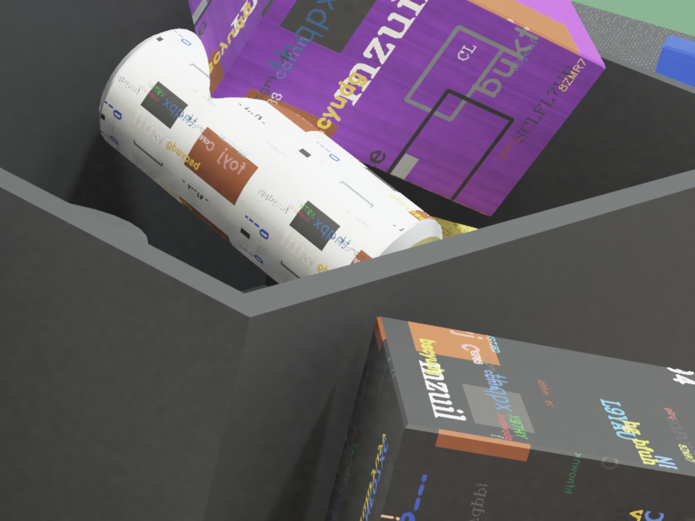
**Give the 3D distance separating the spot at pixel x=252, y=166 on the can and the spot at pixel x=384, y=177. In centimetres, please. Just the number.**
20.9

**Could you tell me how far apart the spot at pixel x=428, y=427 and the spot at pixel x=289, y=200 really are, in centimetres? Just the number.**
24.2

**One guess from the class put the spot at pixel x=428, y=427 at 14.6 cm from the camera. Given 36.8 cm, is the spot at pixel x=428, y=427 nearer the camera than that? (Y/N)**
N

